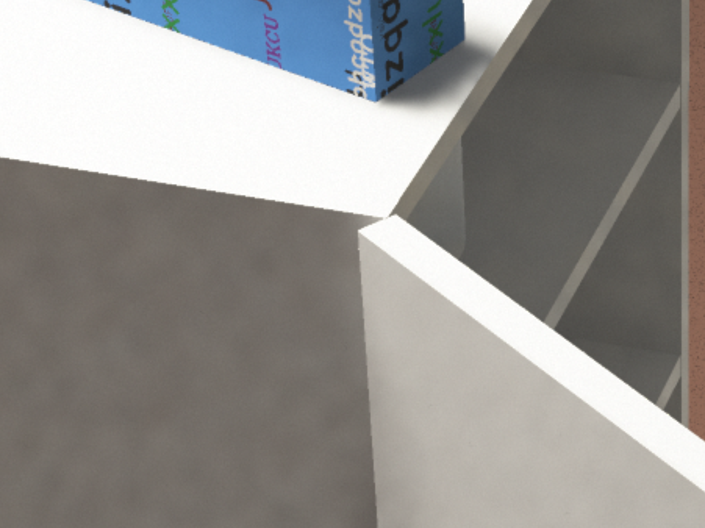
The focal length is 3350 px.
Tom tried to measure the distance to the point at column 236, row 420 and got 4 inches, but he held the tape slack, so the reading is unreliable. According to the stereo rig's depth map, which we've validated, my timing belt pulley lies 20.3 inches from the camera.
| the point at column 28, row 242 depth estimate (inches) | 41.7 |
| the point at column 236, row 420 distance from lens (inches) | 42 |
